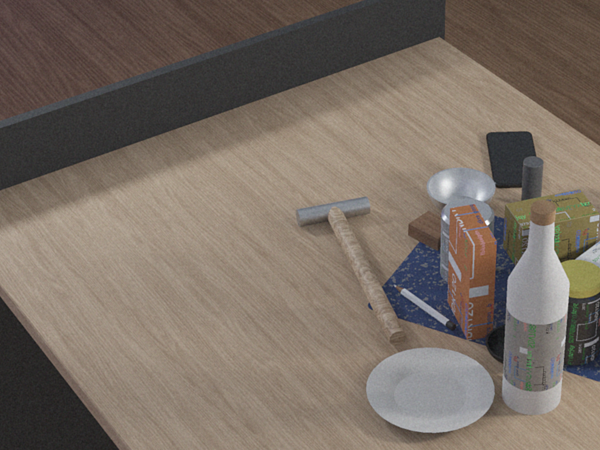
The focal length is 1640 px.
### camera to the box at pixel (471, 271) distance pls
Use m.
The box at pixel (471, 271) sits about 2.17 m away.

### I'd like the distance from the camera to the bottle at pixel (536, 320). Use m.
Depth: 2.02 m.

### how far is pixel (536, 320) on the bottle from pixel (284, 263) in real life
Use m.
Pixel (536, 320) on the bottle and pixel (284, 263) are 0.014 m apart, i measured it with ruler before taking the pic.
0.014 m can't be right. It looks like about 0.49 m.

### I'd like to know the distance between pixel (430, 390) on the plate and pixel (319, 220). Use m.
I get 0.41 m.

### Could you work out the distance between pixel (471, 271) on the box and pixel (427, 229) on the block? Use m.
0.25 m or so.

